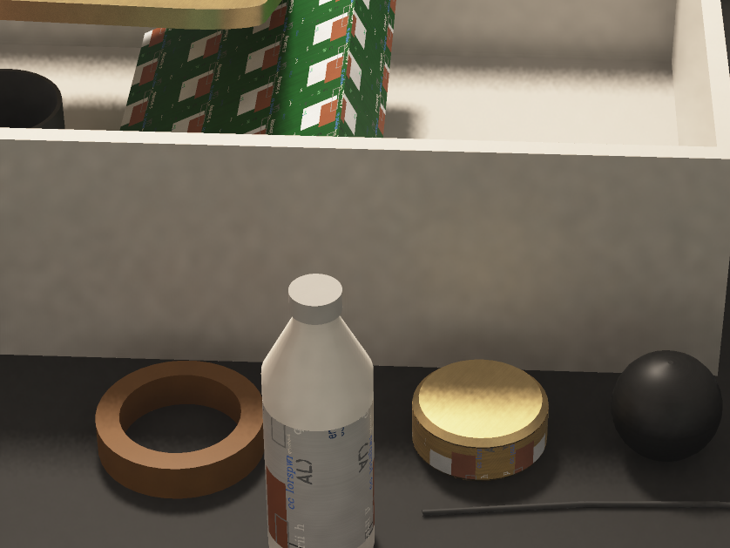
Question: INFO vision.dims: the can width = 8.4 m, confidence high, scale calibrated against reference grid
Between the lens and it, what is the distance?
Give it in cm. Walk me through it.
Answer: 8.4 m can't be right, so I'll go by the picture.
Real span ~ 8.3 cm
Edges: (412, 420), (547, 420)
Span in the image = 547 - 412 = 135 px
Focal length ~ 2390 px
Distance from the camera = focal length * real span / span in the image = 2390 * 8.3 / 135 = 146.9 cm
